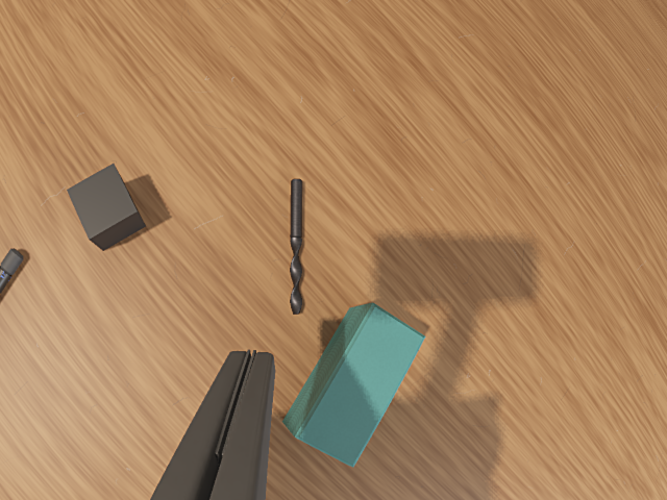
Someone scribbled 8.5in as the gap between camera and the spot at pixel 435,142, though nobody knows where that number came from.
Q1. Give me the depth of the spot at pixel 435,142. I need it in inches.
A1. 8.6in

